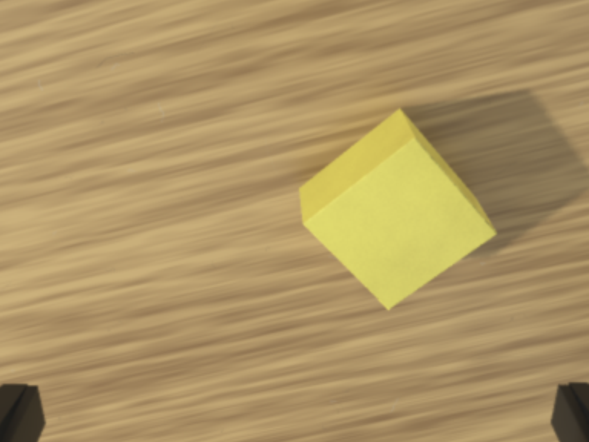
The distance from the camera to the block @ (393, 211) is 23.7 centimetres.
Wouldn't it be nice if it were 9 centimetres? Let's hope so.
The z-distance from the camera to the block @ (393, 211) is 23.7 centimetres.
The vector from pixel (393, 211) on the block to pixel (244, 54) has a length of 7.3 centimetres.
